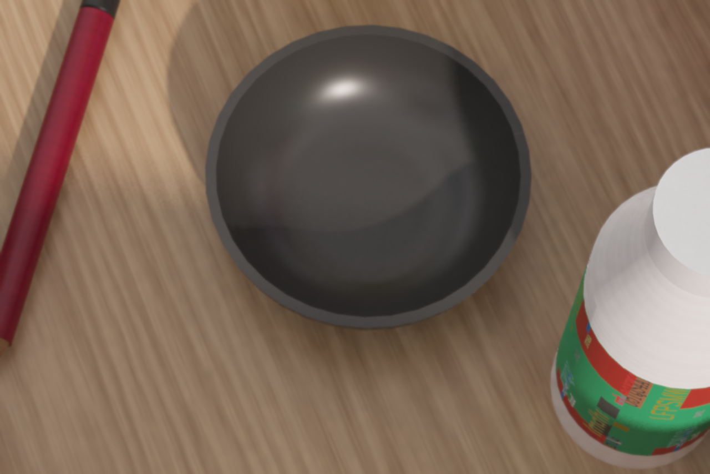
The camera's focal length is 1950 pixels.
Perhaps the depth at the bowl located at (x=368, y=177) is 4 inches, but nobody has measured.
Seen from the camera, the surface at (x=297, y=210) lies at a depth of 22 inches.
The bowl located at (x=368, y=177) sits 22 inches from the camera.
